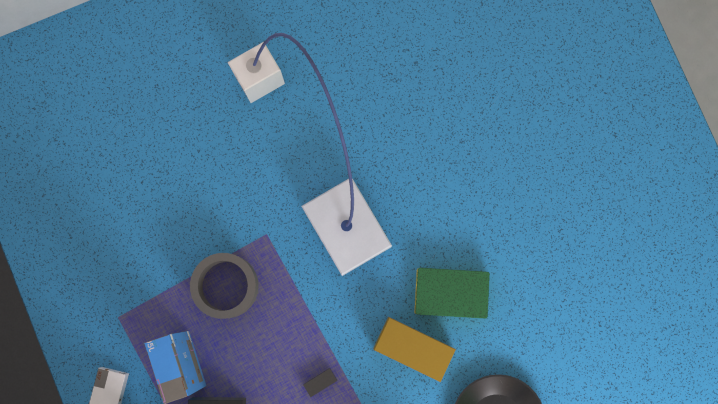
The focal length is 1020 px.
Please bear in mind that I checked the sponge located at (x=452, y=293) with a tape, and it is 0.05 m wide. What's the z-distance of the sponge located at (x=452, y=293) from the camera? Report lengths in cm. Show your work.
Actual size ≈ 5.0 cm (your figure)
Edges: (450, 315), (453, 269)
Size in the image = √((453 − 450)² + (315 − 269)²) = 46 px
Distance = focal length × actual size / size in the image = 1020 × 5.0 / 46 = 110.9 cm
